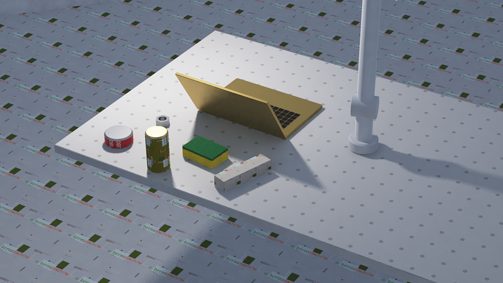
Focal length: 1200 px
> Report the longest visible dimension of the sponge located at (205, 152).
Probably 0.12m.
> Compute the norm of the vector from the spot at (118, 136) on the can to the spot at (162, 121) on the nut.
Just about 0.16m.
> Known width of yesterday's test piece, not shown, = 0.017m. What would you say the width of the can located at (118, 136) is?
0.08m
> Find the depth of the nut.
3.62m.
